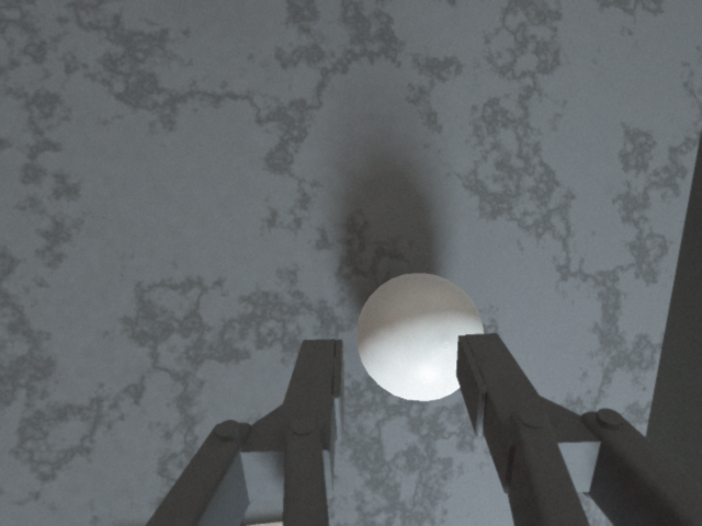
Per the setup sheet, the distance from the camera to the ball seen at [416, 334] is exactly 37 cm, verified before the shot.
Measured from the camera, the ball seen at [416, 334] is 37 cm away.
